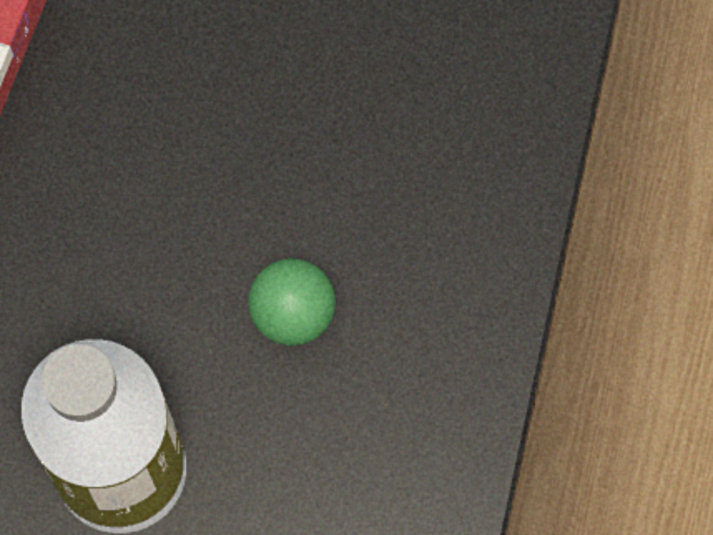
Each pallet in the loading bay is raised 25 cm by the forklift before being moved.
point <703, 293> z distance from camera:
259 cm
